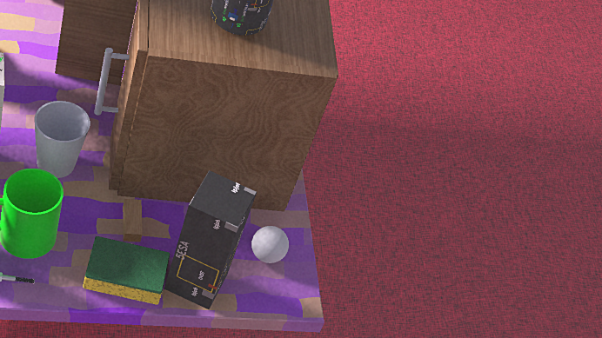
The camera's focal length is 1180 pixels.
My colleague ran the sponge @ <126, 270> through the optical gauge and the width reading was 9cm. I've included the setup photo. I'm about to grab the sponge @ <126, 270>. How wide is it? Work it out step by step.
True span = 9.0 cm, as given
No estimate is needed, so the answer is 9.0 cm.
